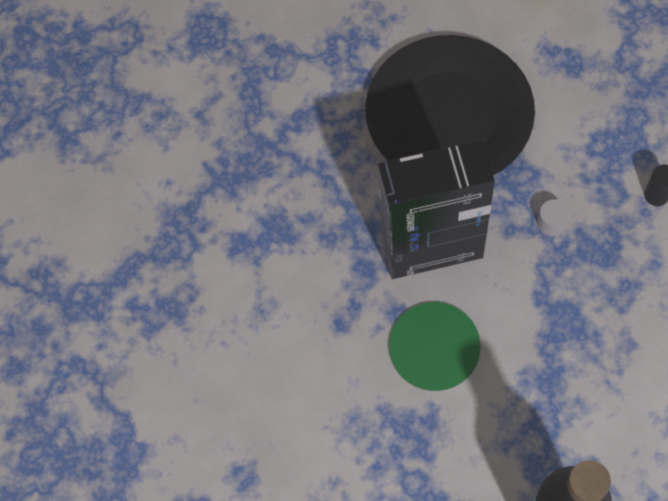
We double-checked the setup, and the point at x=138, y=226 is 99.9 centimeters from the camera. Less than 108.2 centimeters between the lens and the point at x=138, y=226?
yep
